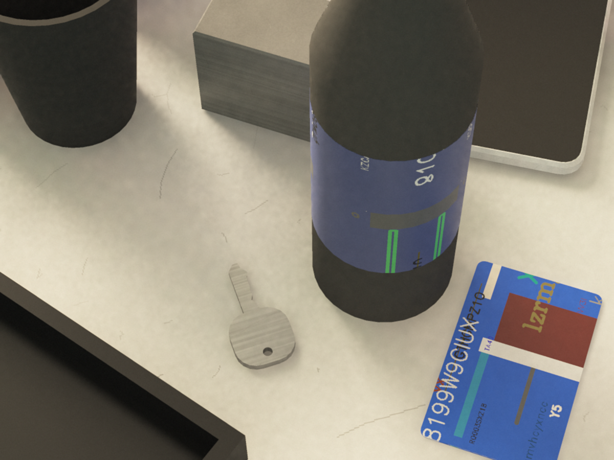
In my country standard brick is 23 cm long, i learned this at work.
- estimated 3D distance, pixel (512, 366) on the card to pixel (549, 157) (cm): 10.2
